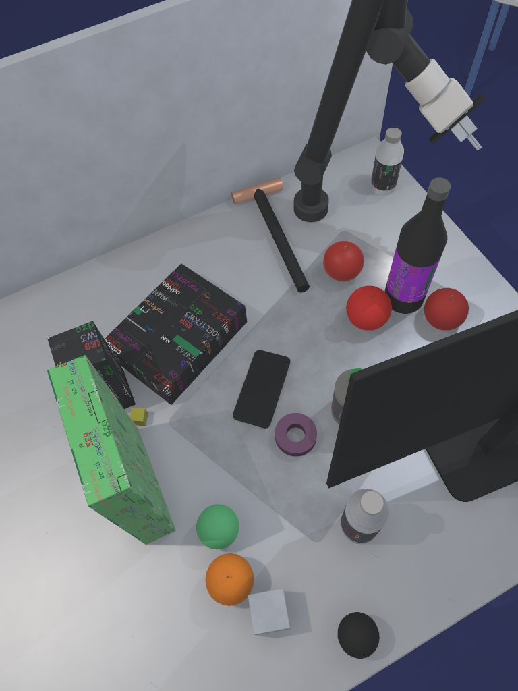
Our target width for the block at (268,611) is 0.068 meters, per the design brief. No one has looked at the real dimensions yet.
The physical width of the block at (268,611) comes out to 0.05 meters.
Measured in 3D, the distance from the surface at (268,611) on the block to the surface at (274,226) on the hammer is 0.714 meters.
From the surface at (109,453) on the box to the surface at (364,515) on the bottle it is 0.353 meters.
